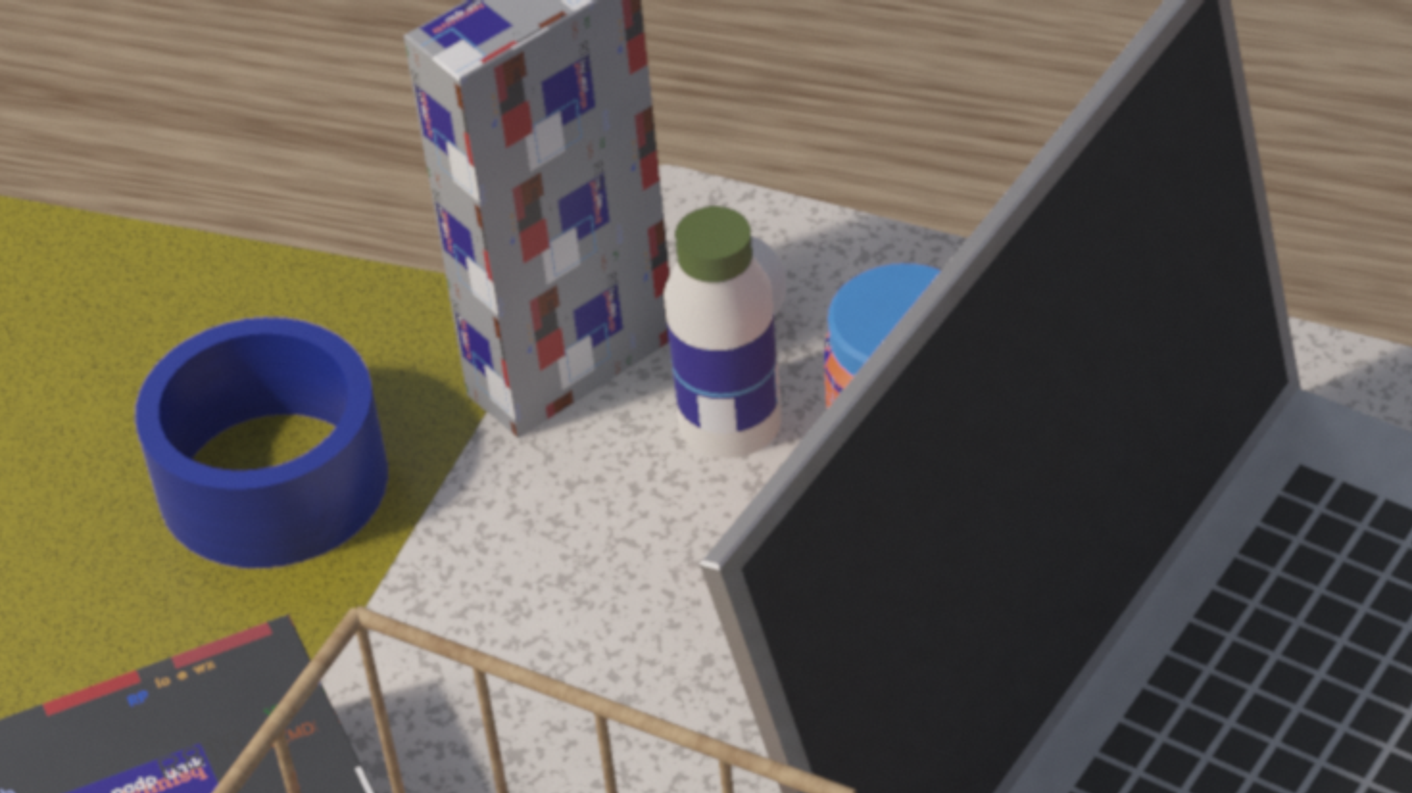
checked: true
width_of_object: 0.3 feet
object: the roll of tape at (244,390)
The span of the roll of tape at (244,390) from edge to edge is 0.3 feet.
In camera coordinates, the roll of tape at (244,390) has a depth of 4.6 feet.
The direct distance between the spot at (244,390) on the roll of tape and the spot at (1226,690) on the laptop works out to 1.4 feet.
